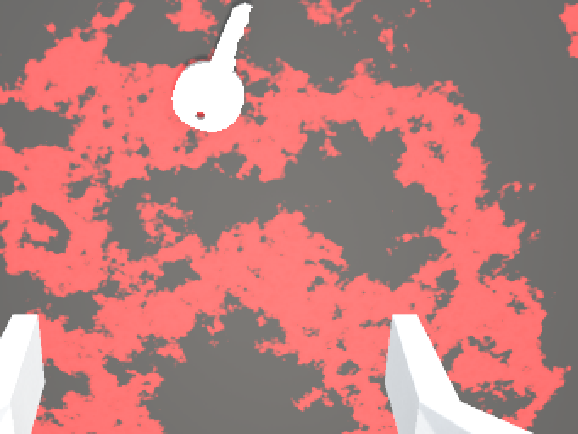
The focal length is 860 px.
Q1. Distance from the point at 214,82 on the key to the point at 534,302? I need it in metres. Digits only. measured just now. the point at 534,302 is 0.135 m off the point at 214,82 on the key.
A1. 0.135

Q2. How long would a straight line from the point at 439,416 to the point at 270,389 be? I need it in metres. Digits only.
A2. 0.203

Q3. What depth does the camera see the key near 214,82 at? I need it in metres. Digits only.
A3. 0.254

